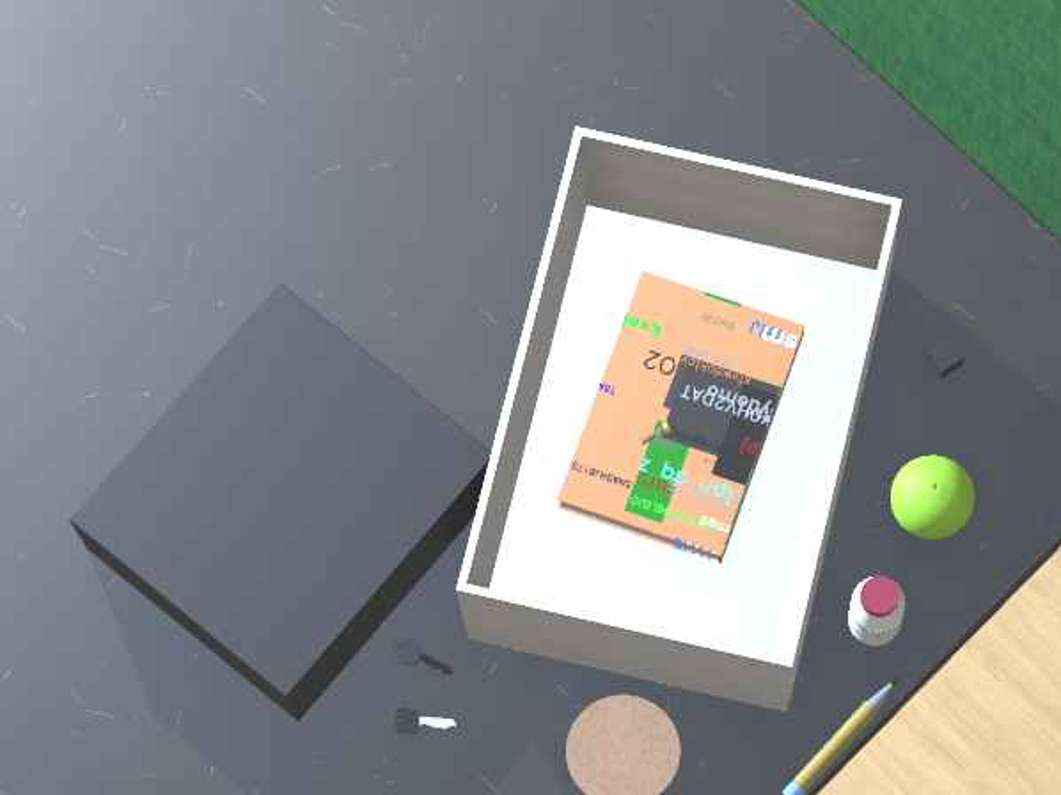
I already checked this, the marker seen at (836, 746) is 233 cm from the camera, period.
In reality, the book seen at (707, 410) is 10 cm wide.
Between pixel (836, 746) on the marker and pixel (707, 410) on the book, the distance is 22 cm.
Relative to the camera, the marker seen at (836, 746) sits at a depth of 233 cm.
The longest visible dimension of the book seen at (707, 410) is 15 cm.
